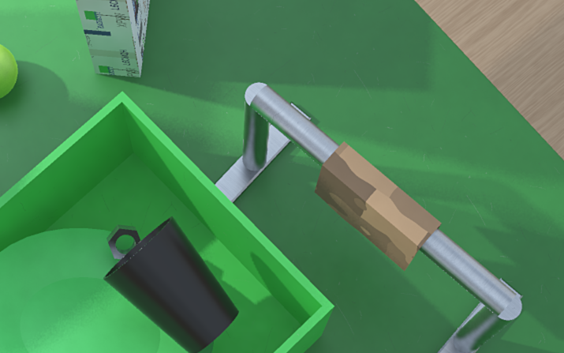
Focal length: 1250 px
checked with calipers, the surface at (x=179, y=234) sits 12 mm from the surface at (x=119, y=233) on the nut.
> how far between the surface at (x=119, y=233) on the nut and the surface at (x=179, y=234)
I think there's been a mix-up: it looks like 11.6 centimetres, not 12 mm.
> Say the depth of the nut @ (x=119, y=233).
128.1 centimetres
